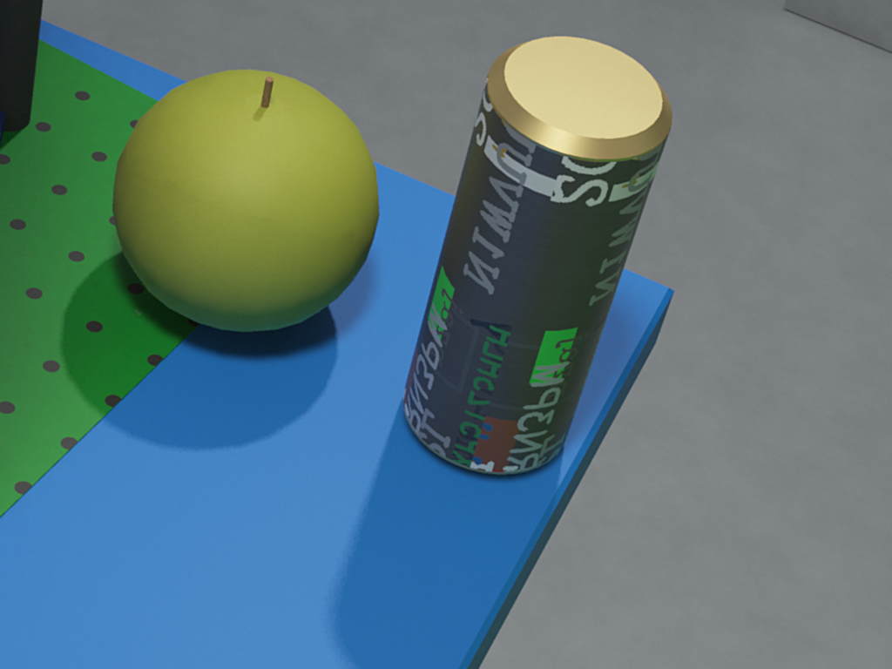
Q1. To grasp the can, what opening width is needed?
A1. 5.2 cm.

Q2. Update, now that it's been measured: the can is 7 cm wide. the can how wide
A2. 7 cm.

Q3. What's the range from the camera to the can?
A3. 91.6 cm.

